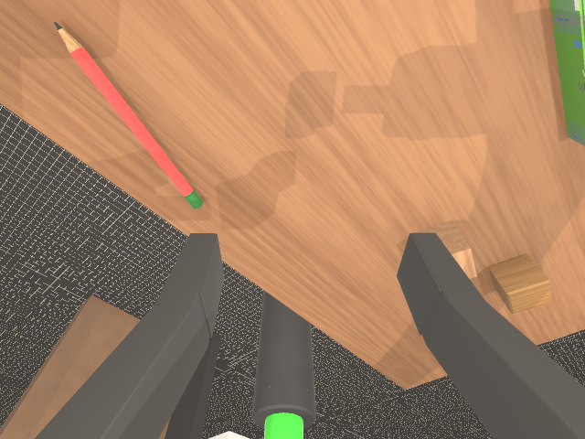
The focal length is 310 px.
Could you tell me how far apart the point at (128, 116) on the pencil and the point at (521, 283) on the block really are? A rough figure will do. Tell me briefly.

Looks like 0.31 meters.

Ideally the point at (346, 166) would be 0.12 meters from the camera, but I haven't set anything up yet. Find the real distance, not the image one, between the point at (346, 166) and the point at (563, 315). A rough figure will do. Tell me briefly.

0.29 meters or so.

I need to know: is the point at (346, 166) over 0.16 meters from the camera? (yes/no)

yes

